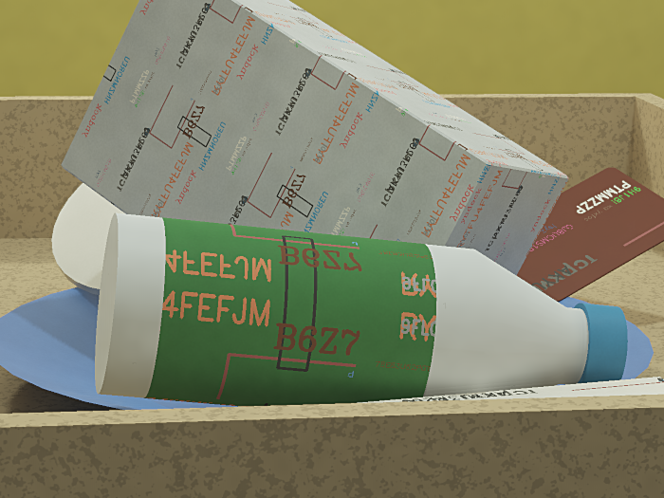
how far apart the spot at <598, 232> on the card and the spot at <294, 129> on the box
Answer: 7.9 inches
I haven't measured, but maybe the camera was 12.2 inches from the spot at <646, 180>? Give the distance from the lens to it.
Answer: 45.1 inches
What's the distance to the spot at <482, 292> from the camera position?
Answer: 27.7 inches
